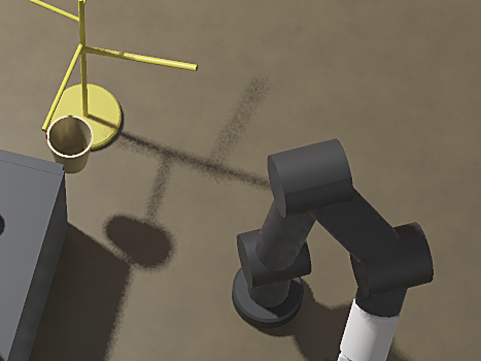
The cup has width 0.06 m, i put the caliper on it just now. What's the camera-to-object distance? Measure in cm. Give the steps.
Physical size ≈ 6.0 cm (your figure)
Opposite edges: (48, 144), (91, 144)
Size in the image = 91 - 48 = 43 px
Focal length ≈ 2160 px
Depth = focal length × physical size / size in the image = 2160 × 6.0 / 43 = 301.4 cm
